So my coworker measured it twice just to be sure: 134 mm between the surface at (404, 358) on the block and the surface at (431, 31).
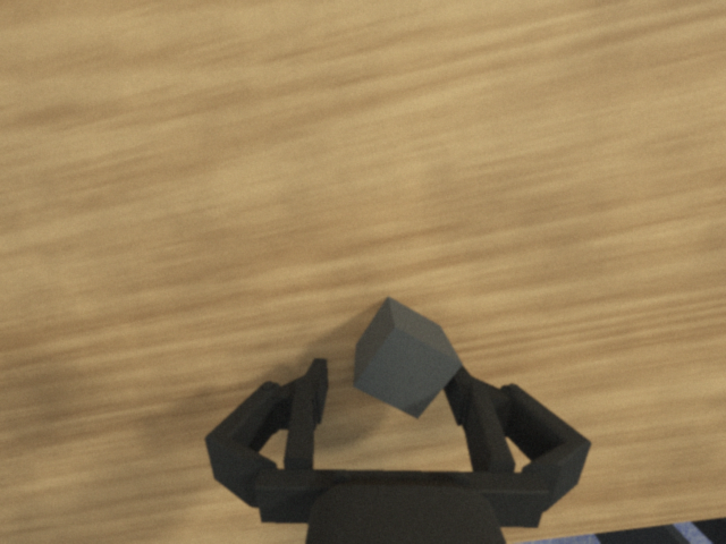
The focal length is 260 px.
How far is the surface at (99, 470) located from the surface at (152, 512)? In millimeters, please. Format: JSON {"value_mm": 48}
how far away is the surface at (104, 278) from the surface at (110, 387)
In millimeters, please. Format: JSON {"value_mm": 70}
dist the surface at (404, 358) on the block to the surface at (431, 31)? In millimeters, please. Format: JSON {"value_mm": 134}
